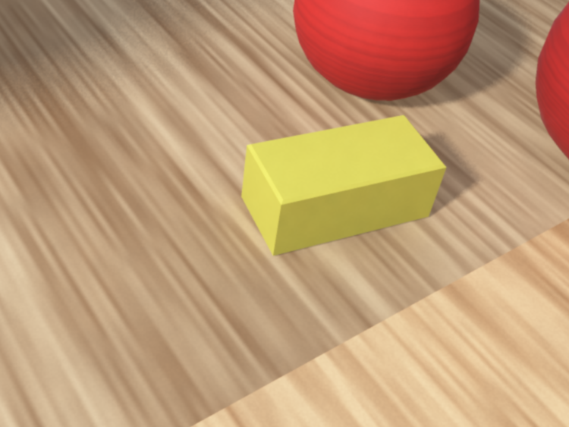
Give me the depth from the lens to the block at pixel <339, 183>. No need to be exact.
About 21 cm.

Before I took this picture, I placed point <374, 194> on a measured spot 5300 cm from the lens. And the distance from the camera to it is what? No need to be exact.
Roughly 22 cm. The 5300 cm figure must have the wrong number or unit.

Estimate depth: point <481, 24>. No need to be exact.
About 33 cm.

